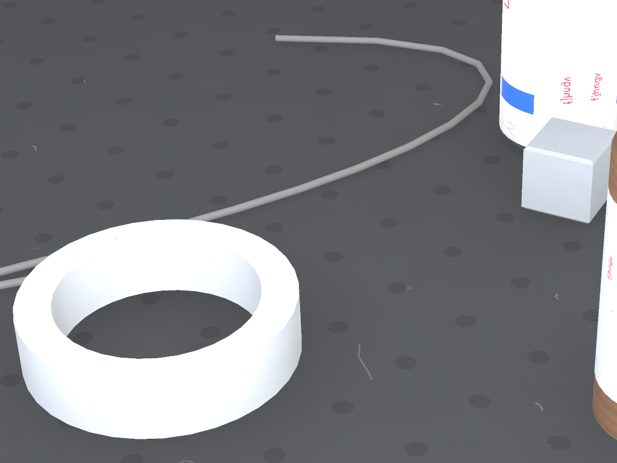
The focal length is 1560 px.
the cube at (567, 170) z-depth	62.6 cm
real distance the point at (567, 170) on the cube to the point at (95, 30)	29.5 cm
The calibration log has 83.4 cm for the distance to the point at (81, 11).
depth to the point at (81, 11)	83.4 cm
